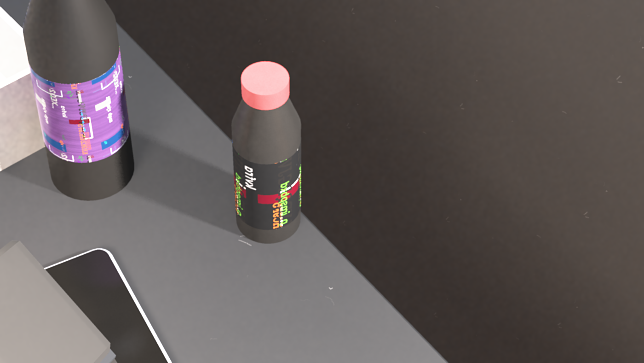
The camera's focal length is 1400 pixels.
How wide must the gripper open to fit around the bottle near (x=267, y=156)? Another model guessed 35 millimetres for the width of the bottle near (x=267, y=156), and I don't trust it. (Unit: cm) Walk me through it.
Depth ≈ 91.0 cm
Opposite edges: (232, 153), (300, 151)
Span in the image = √((300 - 232)² + (153 - 151)²) = 68 px
True span = depth · span in the image / focal length = 91.0 · 68 / 1400 = 4.4 cm
